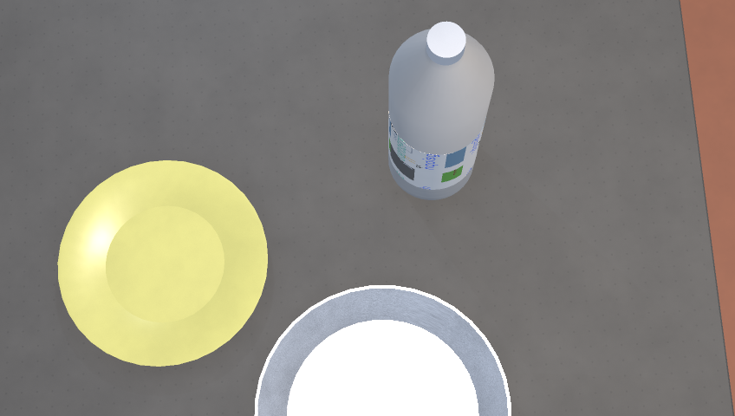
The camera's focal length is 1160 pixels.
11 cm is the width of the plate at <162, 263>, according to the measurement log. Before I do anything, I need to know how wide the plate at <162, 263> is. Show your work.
Physical size = 11.0 cm (from the question)
There's nothing to calculate: the width is 11.0 cm.
